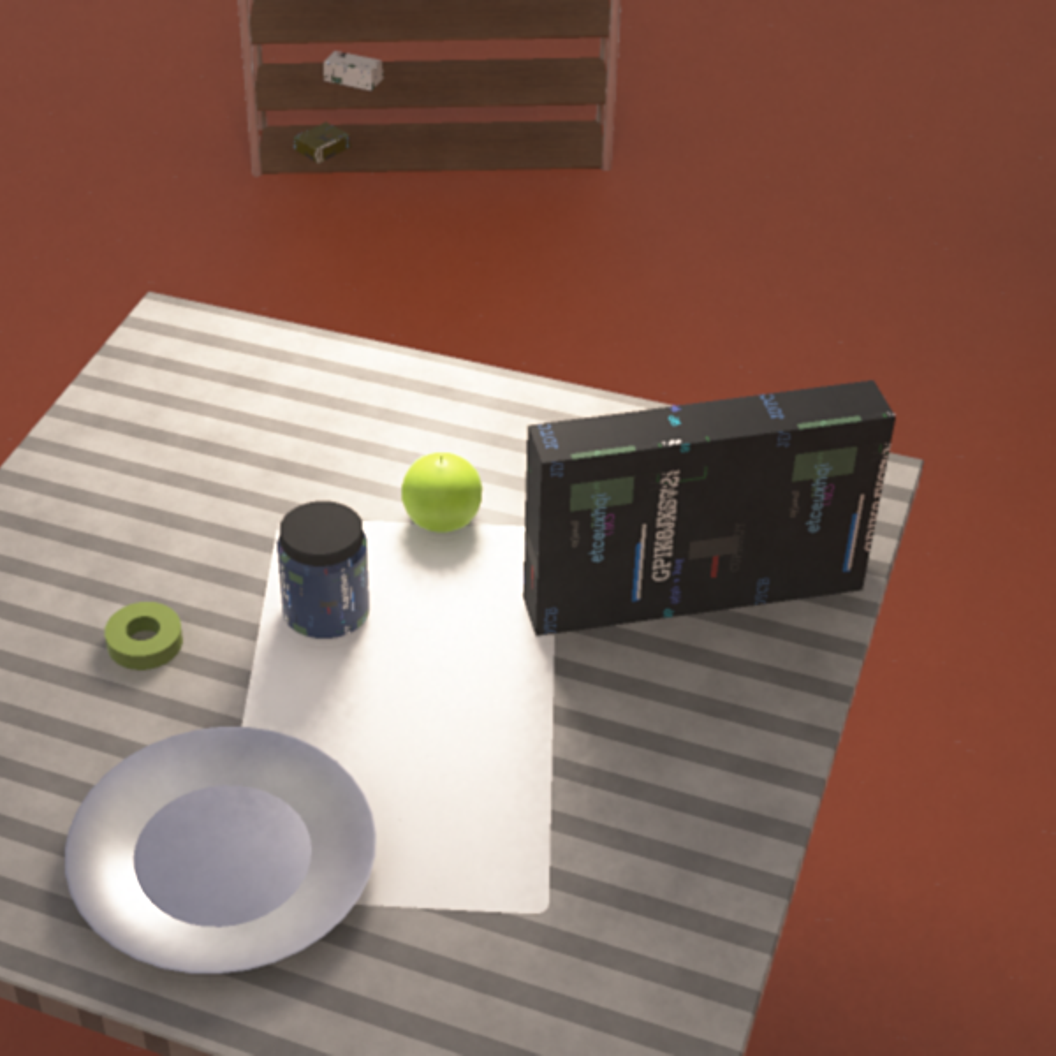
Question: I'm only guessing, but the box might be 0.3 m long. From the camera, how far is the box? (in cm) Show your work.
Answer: Actual span ≈ 32.0 cm
Edge pixels: (525, 531), (882, 484)
Span in pixels = √((882 - 525)² + (531 - 484)²) = 360 px
Focal length ≈ 1920 px
Distance from the camera = focal length · actual span / span in pixels = 1920 · 32.0 / 360 = 170.7 cm
